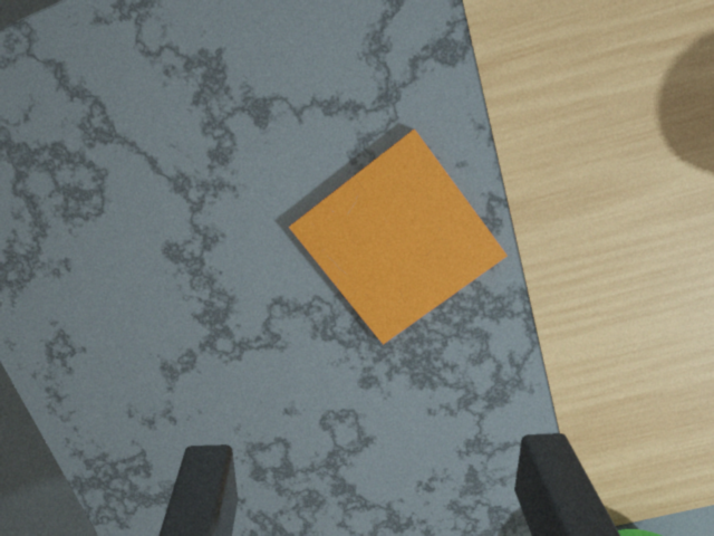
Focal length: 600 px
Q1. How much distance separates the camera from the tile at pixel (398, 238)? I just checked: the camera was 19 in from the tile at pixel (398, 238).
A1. 19 in.

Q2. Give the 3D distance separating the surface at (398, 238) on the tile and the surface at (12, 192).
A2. Roughly 13 in.

